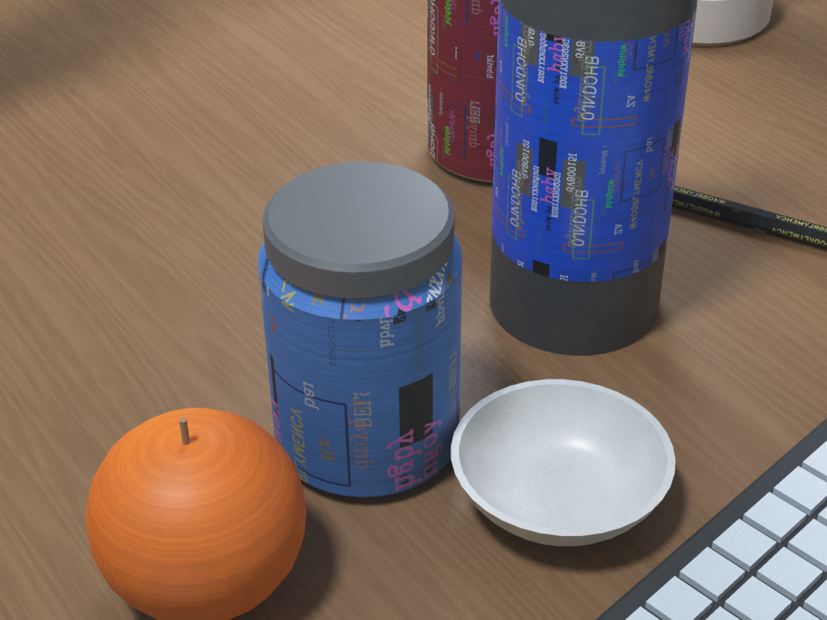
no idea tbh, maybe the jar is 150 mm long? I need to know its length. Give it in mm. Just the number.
126
